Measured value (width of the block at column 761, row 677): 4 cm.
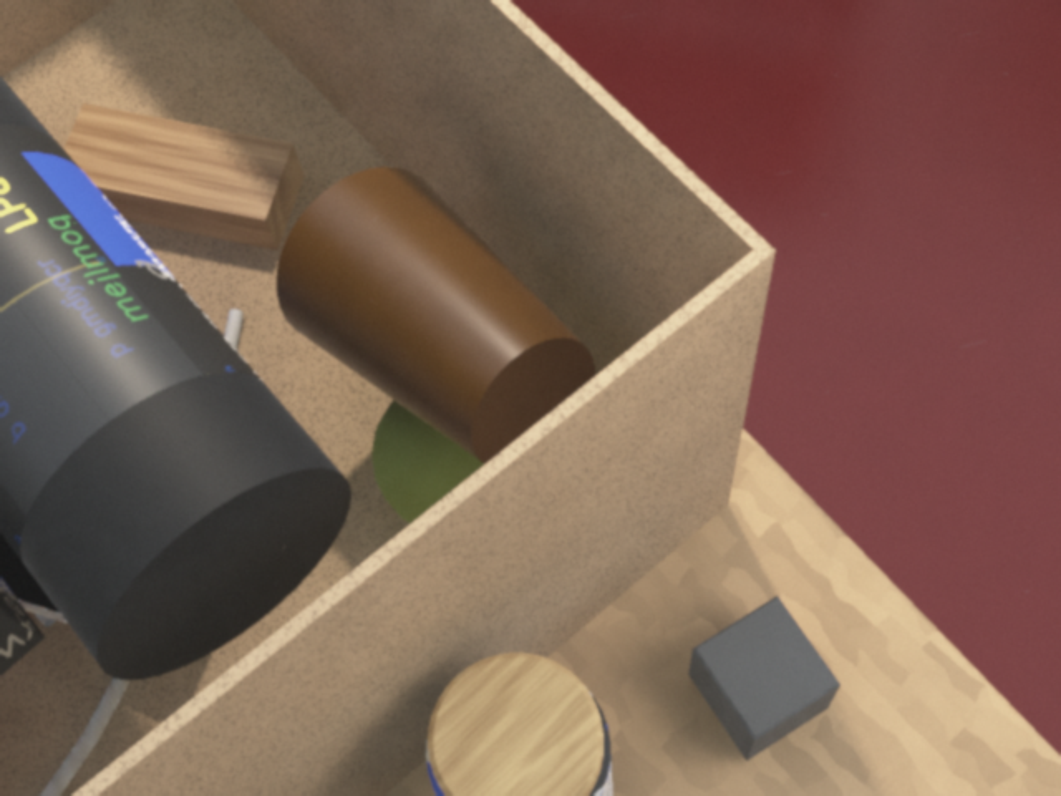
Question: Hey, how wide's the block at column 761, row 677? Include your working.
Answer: Actual size = 4.0 cm, as given
Answer: 4.0 cm
